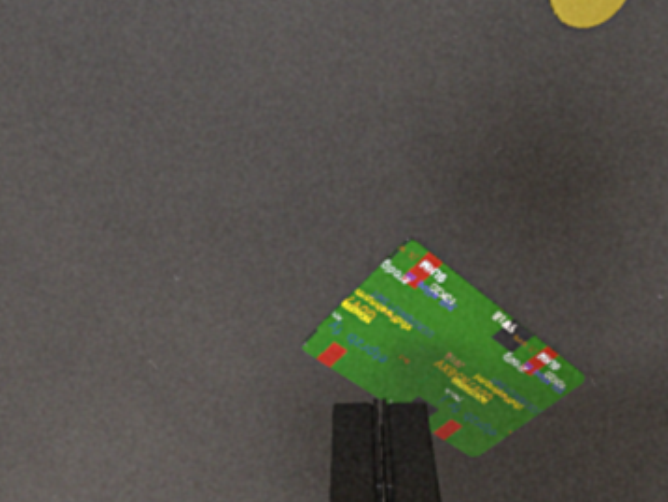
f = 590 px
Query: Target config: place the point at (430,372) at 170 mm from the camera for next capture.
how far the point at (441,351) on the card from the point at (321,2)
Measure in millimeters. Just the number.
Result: 111
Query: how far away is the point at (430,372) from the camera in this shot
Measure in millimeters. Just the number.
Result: 199
